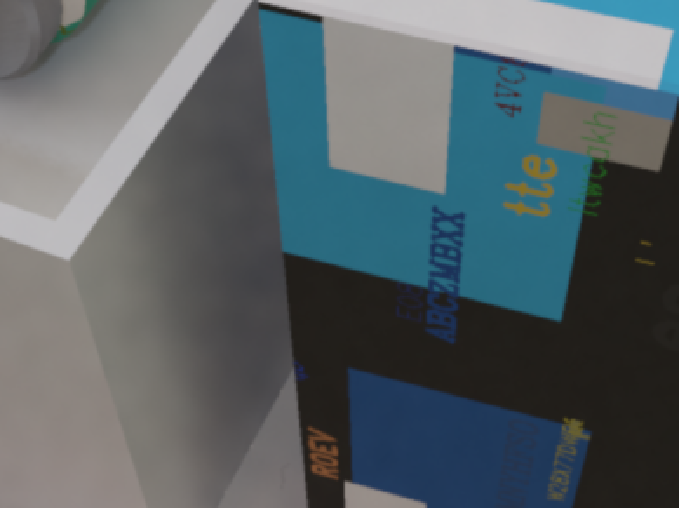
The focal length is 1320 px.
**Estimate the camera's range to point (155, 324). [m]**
0.236

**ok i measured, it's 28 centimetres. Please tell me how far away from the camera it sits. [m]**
0.28

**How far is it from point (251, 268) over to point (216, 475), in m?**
0.062

